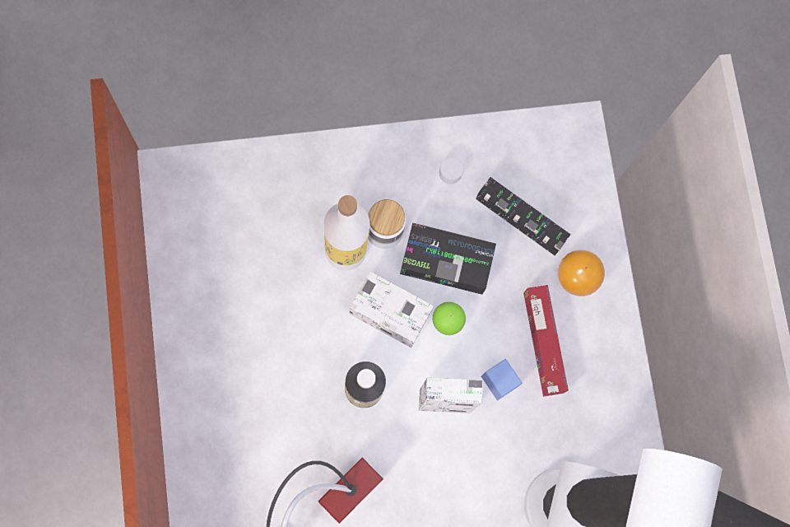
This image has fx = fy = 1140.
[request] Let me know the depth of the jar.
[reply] ~6.5 ft
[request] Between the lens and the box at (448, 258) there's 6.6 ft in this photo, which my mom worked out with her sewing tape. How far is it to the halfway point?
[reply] 3.3 ft
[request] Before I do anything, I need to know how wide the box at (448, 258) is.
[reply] ~0.3 ft
